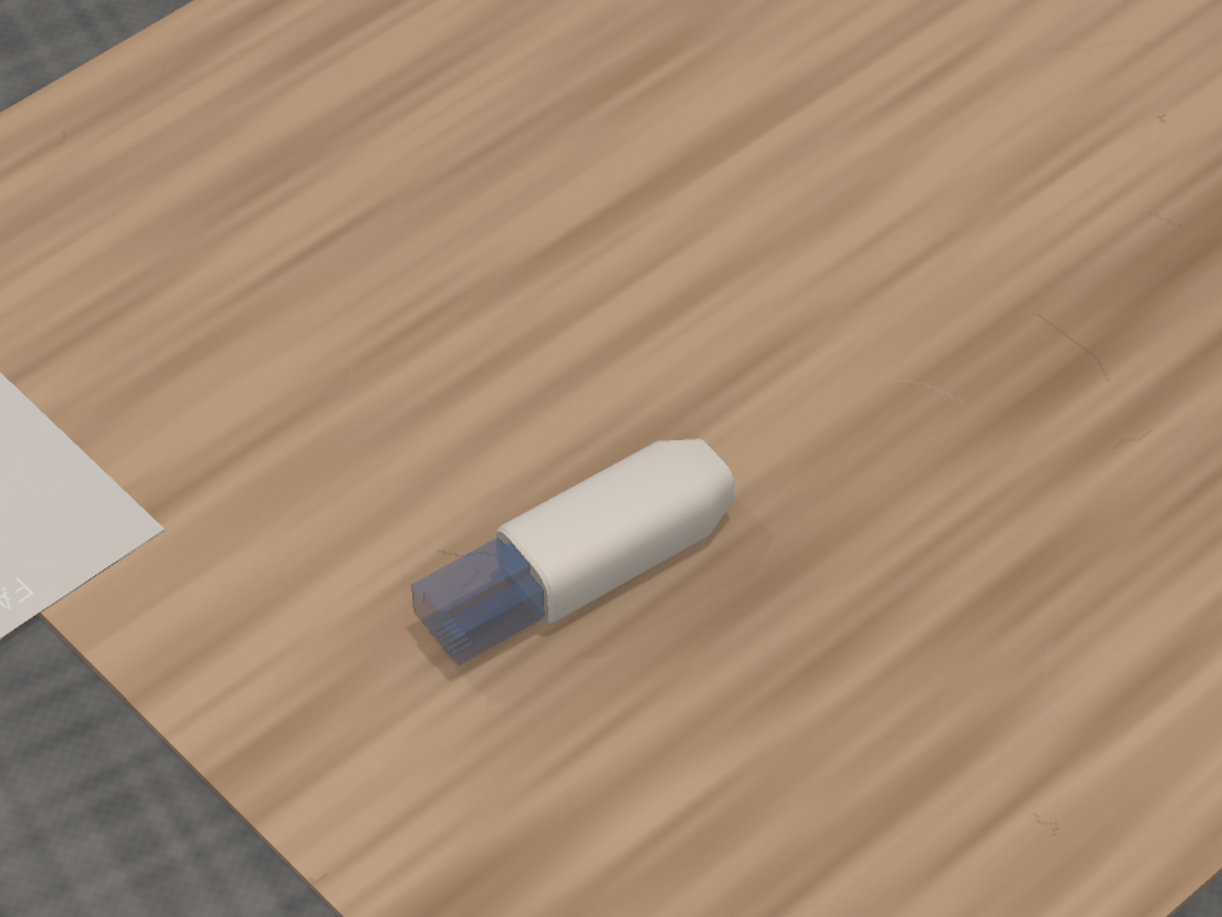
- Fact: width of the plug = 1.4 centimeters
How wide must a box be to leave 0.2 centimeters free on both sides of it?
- 1.8 centimeters
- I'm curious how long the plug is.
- 4.5 centimeters
